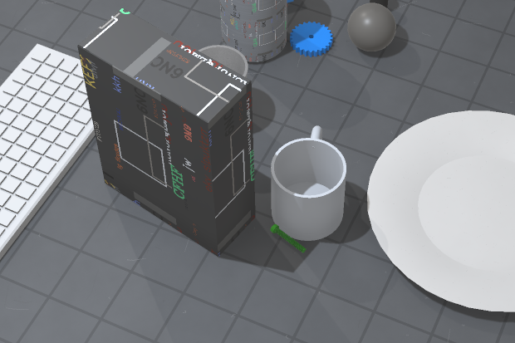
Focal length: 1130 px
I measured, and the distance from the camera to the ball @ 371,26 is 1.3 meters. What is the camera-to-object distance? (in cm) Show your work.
Depth = 130.0 cm, as given
No estimate is needed, so the answer is 130.0 cm.
